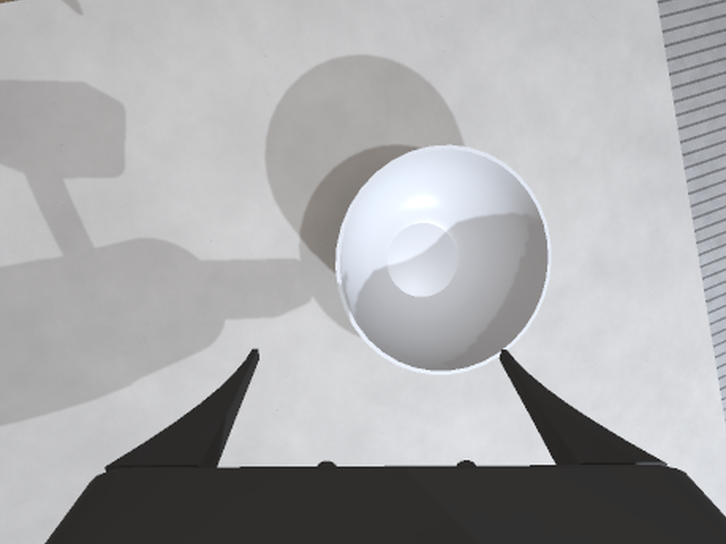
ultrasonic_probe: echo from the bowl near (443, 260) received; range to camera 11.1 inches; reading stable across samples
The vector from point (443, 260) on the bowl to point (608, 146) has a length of 7.8 inches.
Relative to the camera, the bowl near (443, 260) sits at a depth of 11.1 inches.
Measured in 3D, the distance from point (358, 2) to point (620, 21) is 9.8 inches.
